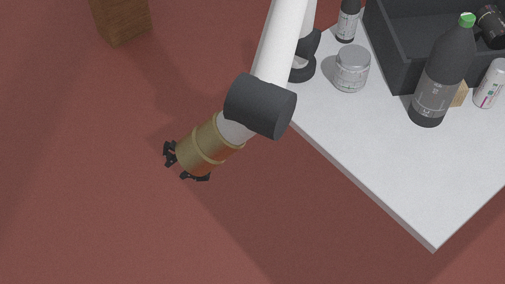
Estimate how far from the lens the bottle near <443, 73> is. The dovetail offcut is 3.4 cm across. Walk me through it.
Actual size ≈ 8.6 cm
Opposite edges: (427, 60), (463, 78)
Size in the image = √((463 - 427)² + (78 - 60)²) = 40 px
Focal length ≈ 510 px
Depth = focal length × actual size / size in the image = 510 × 8.6 / 40 = 109.7 cm
